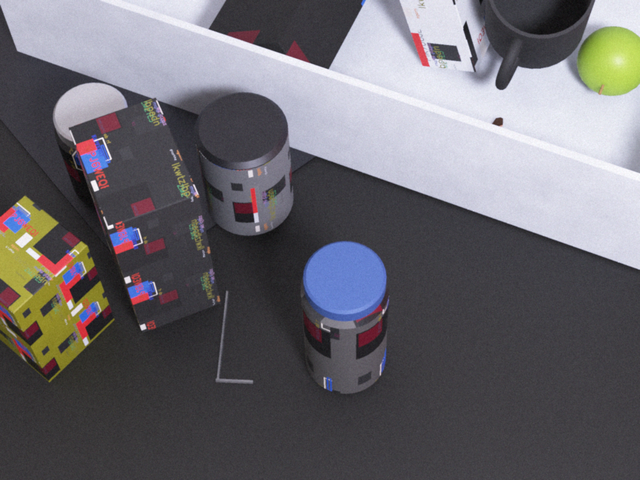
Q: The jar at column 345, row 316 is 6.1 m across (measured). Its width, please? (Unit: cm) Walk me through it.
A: 6.1 m can't be right, so I'll go by the picture.
Distance: about 90.6 cm
Edge pixels: (302, 317), (387, 317)
Span in the image = 387 - 302 = 85 px
Focal length: about 1260 px
Physical span = distance * span in the image / focal length = 90.6 * 85 / 1260 = 6.1 cm
